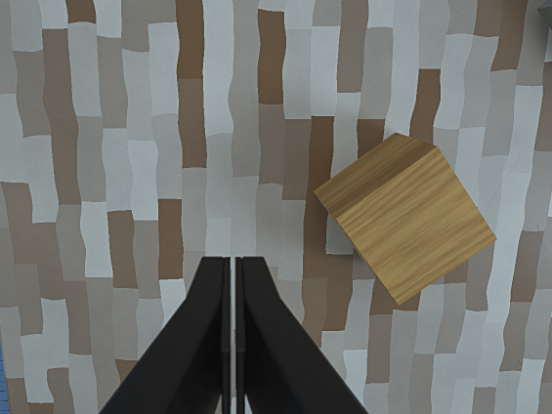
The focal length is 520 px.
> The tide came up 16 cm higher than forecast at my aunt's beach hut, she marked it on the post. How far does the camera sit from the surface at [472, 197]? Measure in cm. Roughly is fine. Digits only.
28
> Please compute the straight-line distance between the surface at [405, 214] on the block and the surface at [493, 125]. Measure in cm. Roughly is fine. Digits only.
9
